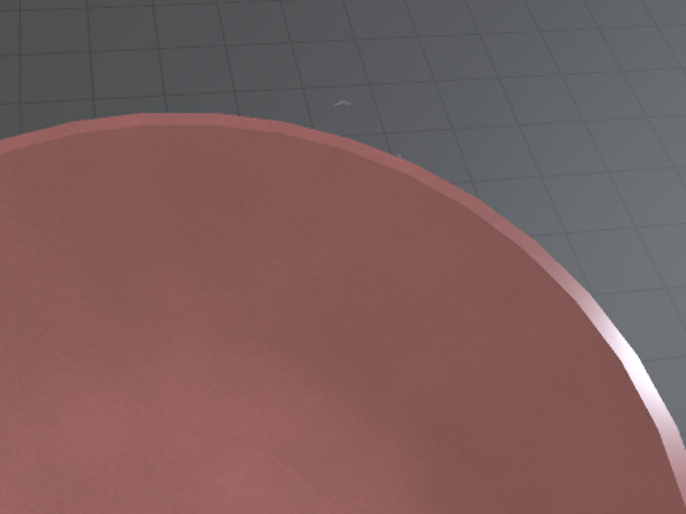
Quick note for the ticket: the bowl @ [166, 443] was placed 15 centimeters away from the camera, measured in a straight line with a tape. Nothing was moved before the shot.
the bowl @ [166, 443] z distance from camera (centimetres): 15
